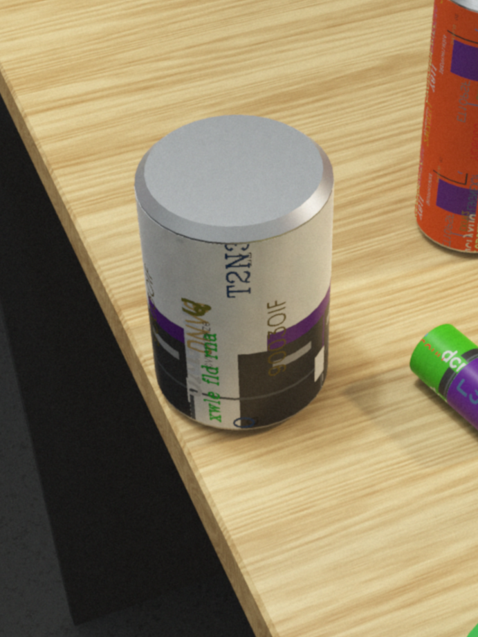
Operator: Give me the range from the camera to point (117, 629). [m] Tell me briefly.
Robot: 1.433 meters from the camera.
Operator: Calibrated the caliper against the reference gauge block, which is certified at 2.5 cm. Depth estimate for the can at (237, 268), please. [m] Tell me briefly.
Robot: Around 0.45 meters.
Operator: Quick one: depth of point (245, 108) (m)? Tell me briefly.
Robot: It's 0.678 meters away.
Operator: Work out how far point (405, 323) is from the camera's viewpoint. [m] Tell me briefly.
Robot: It's roughly 0.56 meters from the lens.
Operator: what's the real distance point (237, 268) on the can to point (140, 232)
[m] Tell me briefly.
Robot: Just about 0.047 meters.
